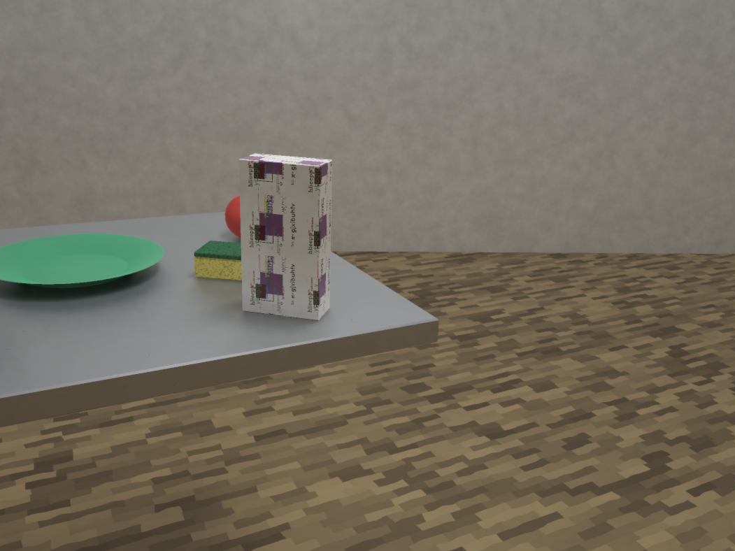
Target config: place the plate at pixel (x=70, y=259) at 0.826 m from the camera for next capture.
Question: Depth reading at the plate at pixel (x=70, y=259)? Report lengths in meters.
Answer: 0.957 m

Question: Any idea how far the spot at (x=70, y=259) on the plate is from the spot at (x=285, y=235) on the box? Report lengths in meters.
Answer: 0.352 m

